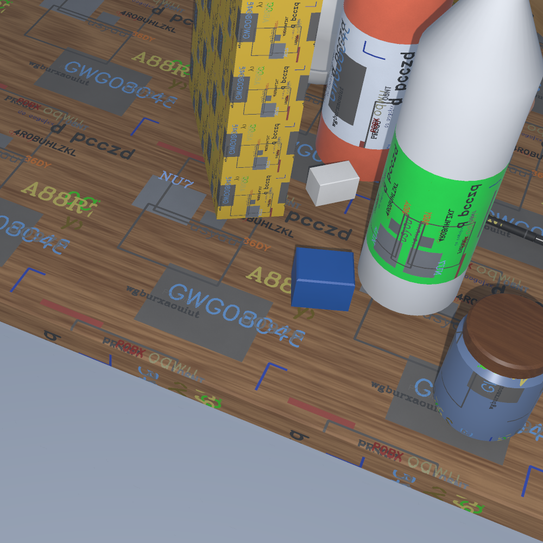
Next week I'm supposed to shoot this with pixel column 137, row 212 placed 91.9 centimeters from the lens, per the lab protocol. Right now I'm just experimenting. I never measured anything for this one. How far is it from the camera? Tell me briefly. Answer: It's 91 centimeters away.
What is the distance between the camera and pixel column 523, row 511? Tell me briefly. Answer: Pixel column 523, row 511 sits about 76.2 centimeters away.
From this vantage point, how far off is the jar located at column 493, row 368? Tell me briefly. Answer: 73.3 centimeters.
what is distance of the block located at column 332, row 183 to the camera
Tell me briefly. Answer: It's 92.4 centimeters away.
